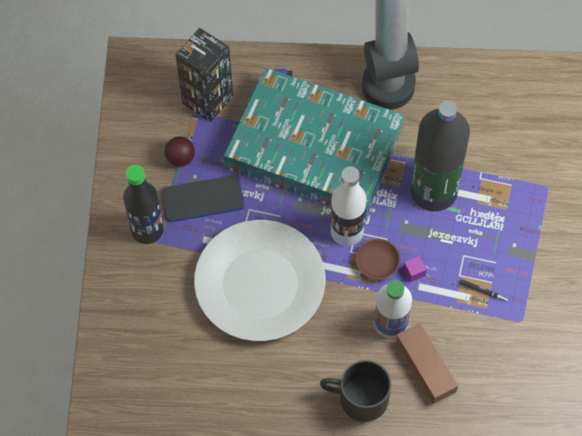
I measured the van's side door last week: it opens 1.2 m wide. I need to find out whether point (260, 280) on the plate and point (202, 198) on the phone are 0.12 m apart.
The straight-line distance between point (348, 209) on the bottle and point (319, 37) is 1.44 m.
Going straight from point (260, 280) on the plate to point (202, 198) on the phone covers 0.19 m.
